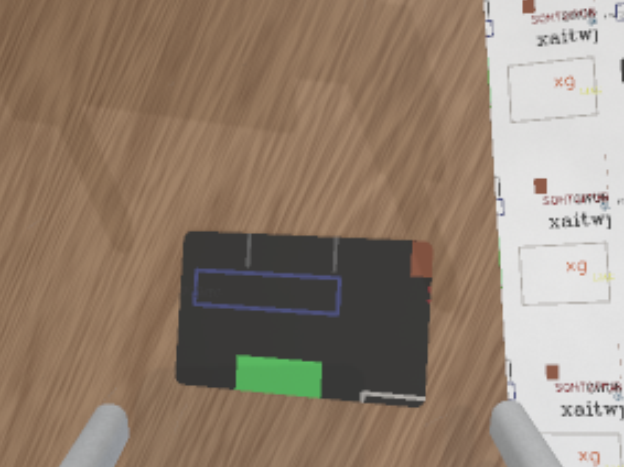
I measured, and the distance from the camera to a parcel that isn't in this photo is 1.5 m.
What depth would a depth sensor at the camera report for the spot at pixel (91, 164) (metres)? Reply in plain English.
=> The z-distance from the camera to the spot at pixel (91, 164) is 0.198 m.
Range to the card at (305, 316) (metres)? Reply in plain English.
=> Along the camera's viewing axis, the card at (305, 316) is 0.178 m out.
